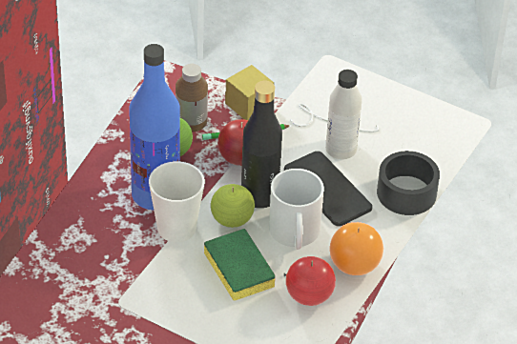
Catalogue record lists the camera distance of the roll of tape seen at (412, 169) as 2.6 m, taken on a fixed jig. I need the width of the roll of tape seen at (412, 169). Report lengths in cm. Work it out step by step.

Depth = 260.0 cm (given)
Edge pixels: (378, 179), (438, 186)
Size in pixels = √((438 − 378)² + (186 − 179)²) = 60 px
Focal length ≈ 1850 px
Real size = depth × size in pixels ÷ focal length = 260.0 × 60 ÷ 1850 = 8.4 cm
